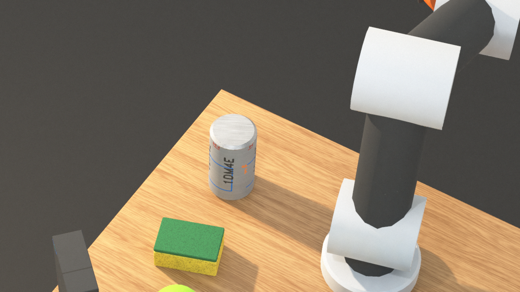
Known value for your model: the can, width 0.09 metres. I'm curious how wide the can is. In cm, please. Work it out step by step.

True span ≈ 9.0 cm, as given
Answer: 9.0 cm
